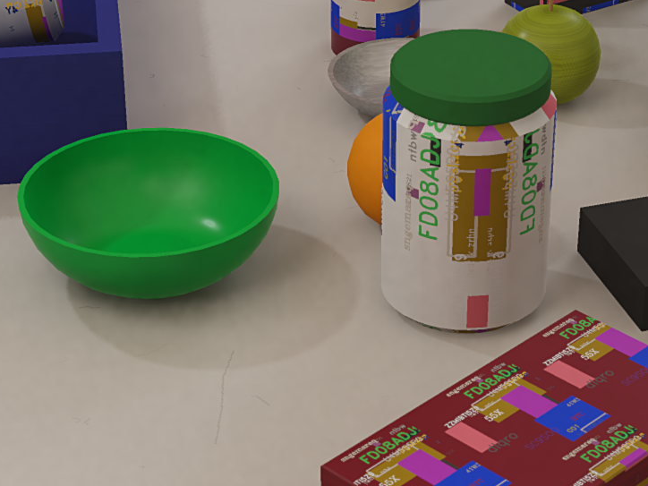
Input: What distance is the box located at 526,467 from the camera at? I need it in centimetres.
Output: 83.2
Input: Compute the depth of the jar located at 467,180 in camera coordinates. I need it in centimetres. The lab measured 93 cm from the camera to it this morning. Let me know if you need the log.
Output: 93
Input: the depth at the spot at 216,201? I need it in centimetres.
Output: 105.8
